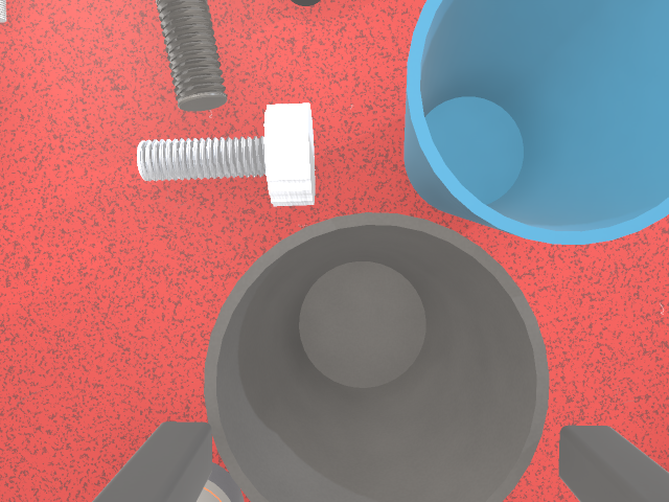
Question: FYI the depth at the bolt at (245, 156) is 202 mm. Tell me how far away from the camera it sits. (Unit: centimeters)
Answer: 20.2 centimetres

